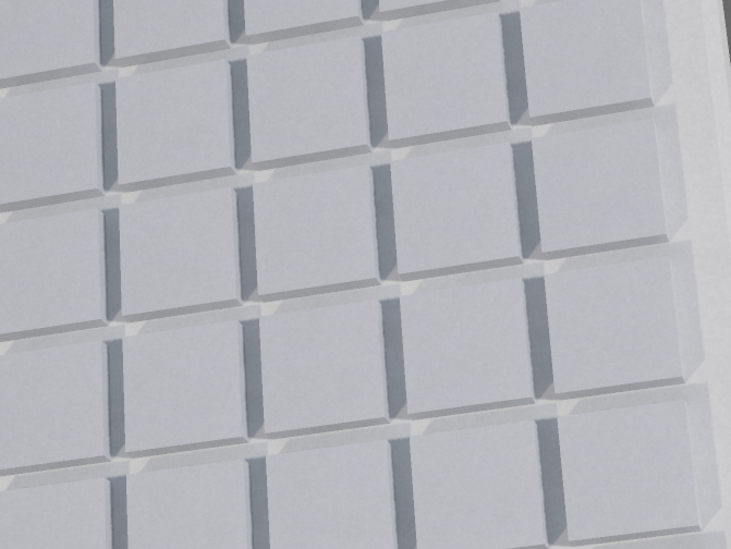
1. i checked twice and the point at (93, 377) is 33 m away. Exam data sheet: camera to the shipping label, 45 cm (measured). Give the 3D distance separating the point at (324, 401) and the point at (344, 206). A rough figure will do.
That's roughly 3 cm.
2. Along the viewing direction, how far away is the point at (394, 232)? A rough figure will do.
33 cm.
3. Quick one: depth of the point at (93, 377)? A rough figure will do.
That 33 m doesn't fit this picture. I'd estimate 33 cm.
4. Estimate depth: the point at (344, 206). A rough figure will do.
About 33 cm from the camera.
